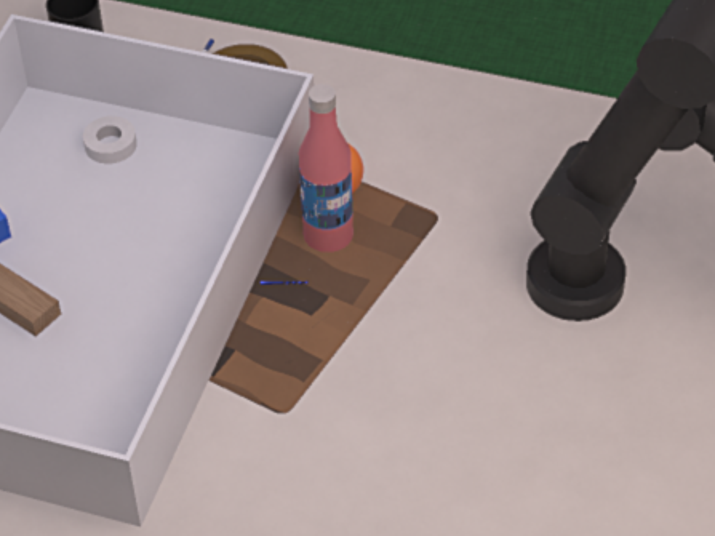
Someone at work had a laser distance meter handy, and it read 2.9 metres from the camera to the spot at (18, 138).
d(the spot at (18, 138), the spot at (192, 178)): 0.28 metres
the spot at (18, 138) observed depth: 2.9 metres
